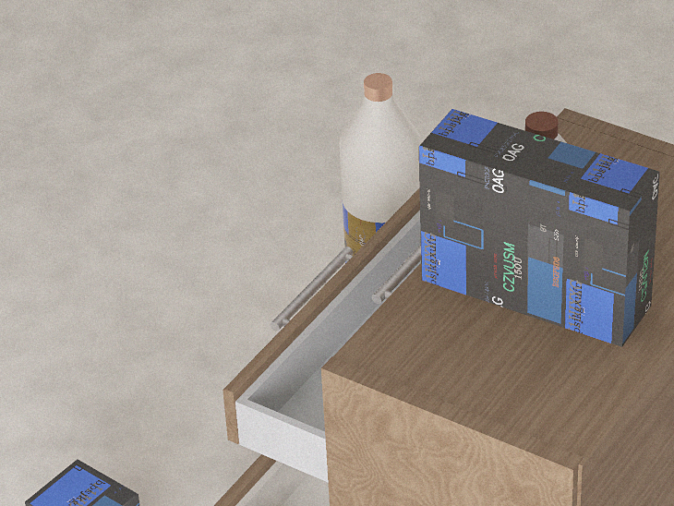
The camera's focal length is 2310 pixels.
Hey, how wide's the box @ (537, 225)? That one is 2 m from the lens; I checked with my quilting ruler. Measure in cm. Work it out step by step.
Depth = 200.0 cm (given)
Edge pixels: (420, 192), (652, 262)
Apparent size = √((652 - 420)² + (262 - 192)²) = 242 px
Physical size = depth · apparent size / focal length = 200.0 · 242 / 2310 = 21.0 cm
